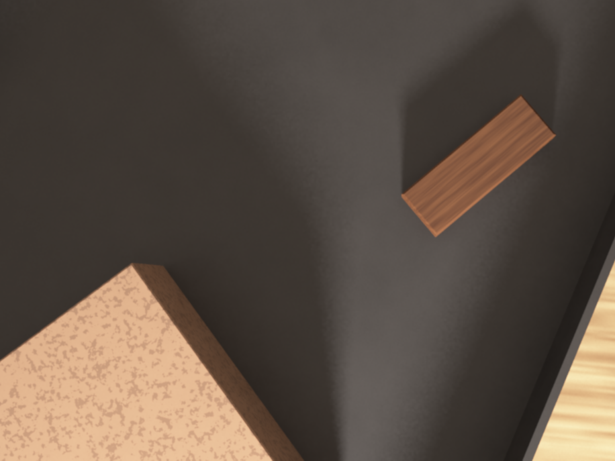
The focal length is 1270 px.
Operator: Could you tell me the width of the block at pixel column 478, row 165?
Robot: approximately 30 mm
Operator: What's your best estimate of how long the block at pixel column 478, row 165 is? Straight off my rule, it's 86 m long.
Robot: I think there's been a mix-up: it looks like 86 mm, not 86 m.
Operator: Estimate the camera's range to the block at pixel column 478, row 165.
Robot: approximately 687 mm
